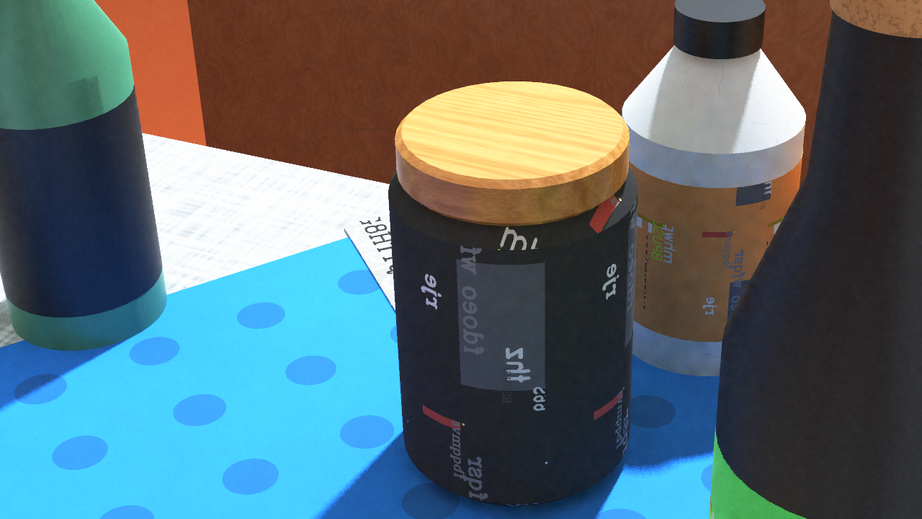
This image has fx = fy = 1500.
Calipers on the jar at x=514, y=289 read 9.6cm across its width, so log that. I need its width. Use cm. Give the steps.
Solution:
True size ≈ 9.6 cm (from the question)
No estimate is needed, so the answer is 9.6 cm.
